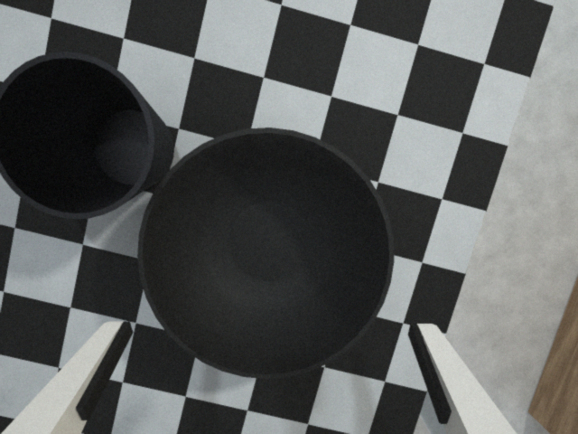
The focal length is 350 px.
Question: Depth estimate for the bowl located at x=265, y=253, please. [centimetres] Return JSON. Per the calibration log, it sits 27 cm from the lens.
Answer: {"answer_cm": 27}

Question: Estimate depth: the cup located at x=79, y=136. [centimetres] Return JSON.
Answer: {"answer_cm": 24.2}

